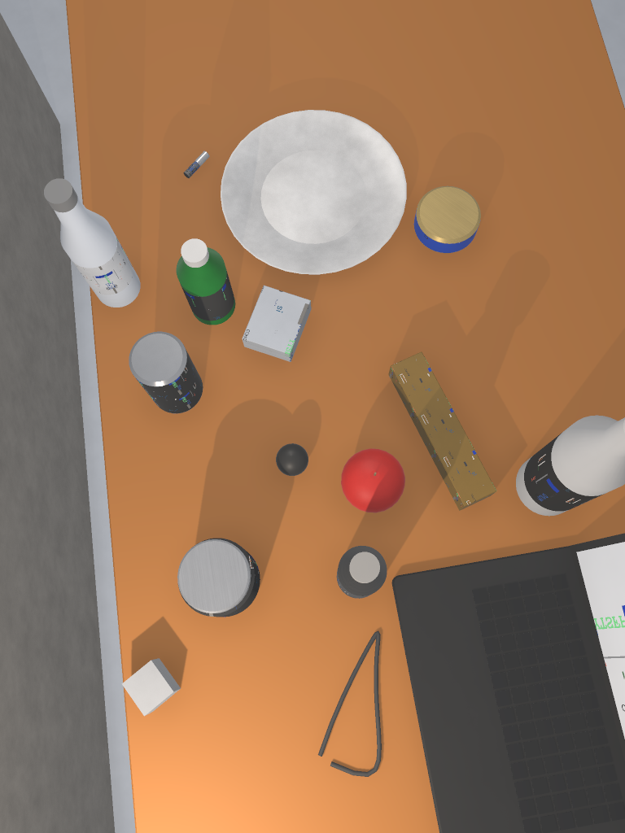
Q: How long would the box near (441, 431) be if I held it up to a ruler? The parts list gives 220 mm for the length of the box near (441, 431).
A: 220 mm.
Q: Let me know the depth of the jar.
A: 901 mm.
